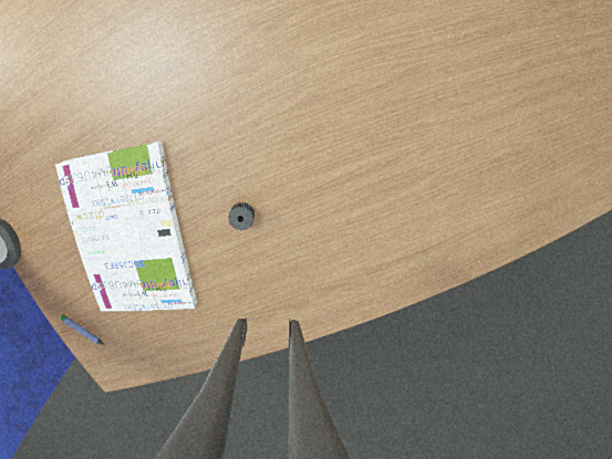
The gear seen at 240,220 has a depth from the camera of 442 mm.
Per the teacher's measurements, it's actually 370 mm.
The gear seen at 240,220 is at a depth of 370 mm.
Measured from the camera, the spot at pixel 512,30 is 312 mm away.
